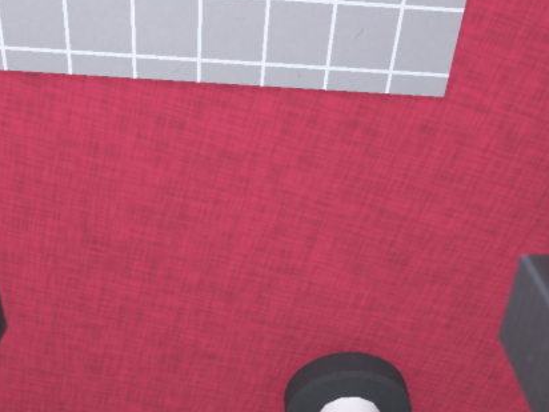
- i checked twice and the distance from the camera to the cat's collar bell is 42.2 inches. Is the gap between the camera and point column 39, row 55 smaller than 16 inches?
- Yes.
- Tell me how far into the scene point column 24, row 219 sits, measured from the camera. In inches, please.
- 15.8 inches.
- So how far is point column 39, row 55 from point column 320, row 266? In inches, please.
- 8.1 inches.
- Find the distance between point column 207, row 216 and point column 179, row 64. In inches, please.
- 3.7 inches.
